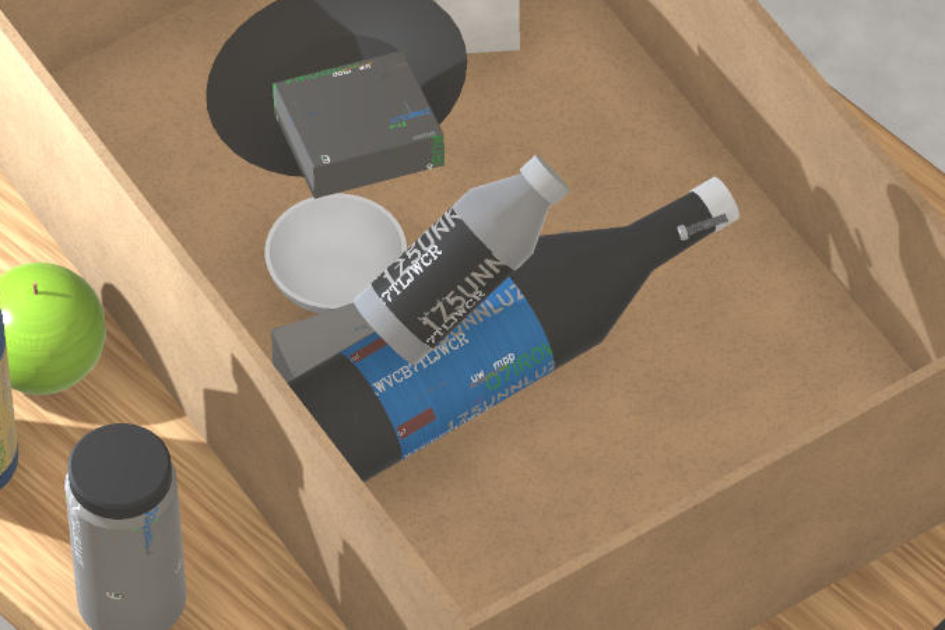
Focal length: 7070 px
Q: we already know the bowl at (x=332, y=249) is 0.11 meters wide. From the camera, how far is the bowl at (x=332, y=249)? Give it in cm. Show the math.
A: True span = 11.0 cm (as stated)
Edge pixels: (283, 292), (374, 202)
Apparent span = sqrt((374 - 283)^2 + (292 - 202)^2) = 128 px
Distance = focal length * true span / apparent span = 7070 * 11.0 / 128 = 607.6 cm
